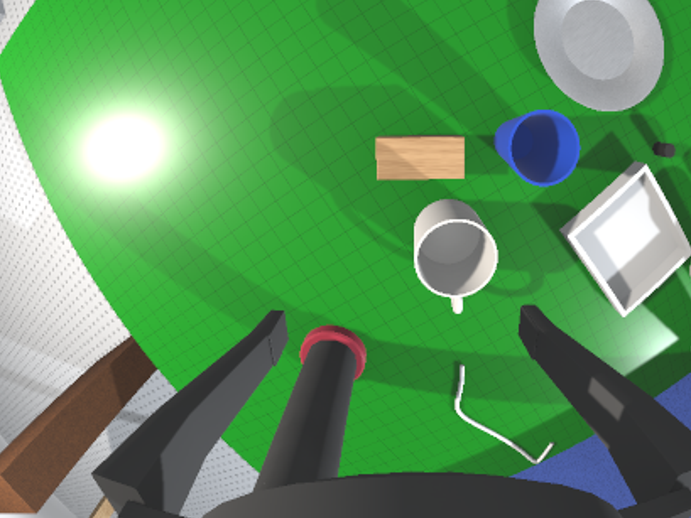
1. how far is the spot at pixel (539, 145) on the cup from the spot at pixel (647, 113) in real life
6.7 in.
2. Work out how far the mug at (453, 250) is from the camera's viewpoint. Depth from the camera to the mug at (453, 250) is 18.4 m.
That 18.4 m doesn't fit this picture. I'd estimate 18.4 in.
